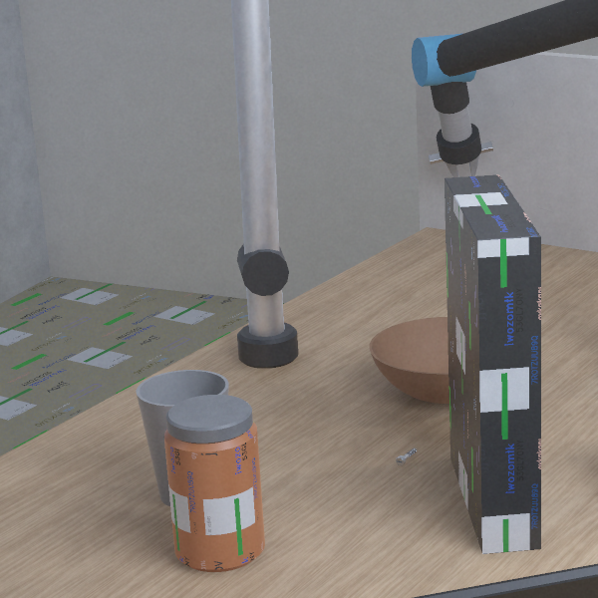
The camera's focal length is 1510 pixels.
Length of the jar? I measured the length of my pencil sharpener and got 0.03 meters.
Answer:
Estimated 0.15 meters.
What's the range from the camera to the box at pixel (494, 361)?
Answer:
The depth is 1.26 meters.
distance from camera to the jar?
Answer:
Roughly 1.27 meters.
